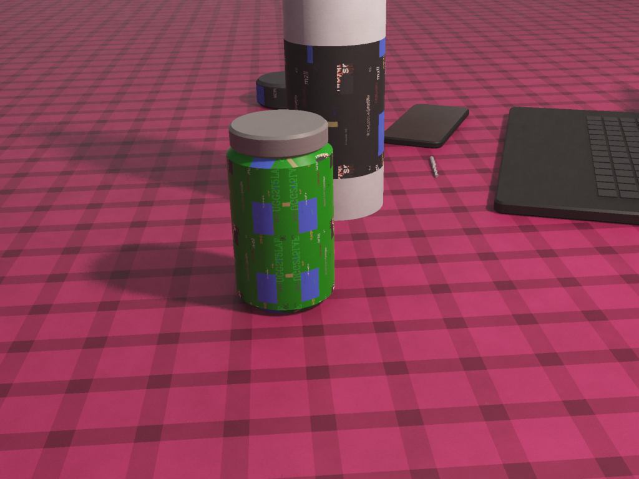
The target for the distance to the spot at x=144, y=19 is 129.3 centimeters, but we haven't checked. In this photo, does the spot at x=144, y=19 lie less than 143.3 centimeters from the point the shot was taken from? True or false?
false

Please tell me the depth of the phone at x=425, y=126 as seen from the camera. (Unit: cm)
The distance between the lens and the phone at x=425, y=126 is 91 centimeters.

